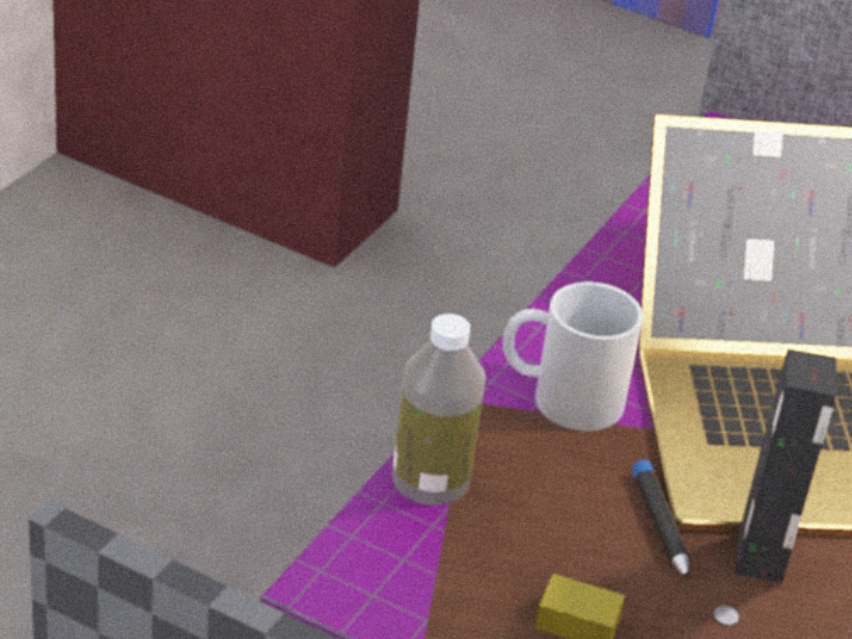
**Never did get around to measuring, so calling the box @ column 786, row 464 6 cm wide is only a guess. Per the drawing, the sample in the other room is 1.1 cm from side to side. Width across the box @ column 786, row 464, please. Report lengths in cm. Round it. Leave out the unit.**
4

